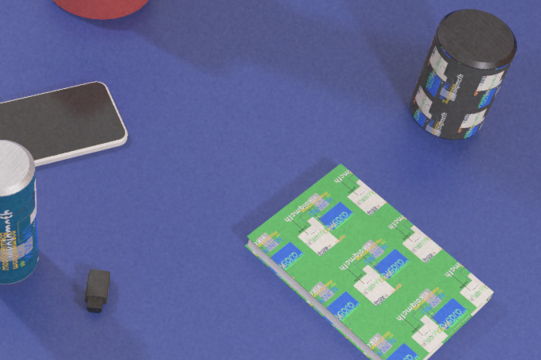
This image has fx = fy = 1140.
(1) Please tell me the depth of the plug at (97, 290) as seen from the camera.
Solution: Around 93.7 cm
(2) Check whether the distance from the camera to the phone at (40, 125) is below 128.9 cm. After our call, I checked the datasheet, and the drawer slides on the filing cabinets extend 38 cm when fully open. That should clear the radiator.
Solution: Yes
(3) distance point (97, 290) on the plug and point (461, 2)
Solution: Around 52.9 cm
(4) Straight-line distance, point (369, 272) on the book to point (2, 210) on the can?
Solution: Around 31.9 cm
